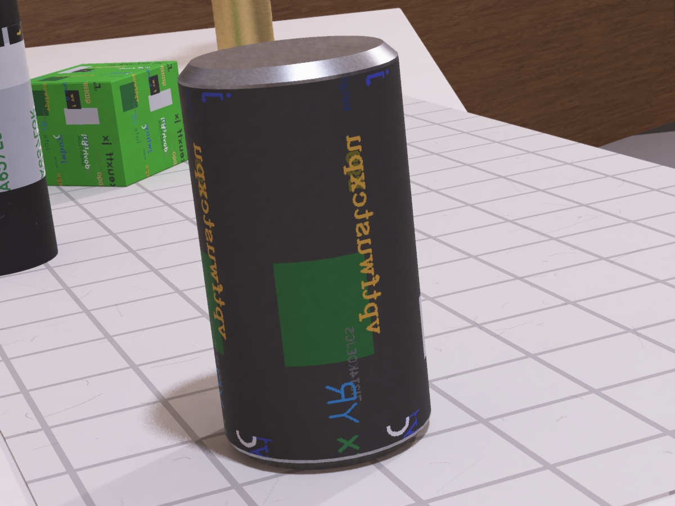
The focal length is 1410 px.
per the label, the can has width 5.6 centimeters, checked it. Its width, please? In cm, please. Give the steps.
Physical span ≈ 5.6 cm (as stated)
Answer: 5.6 cm
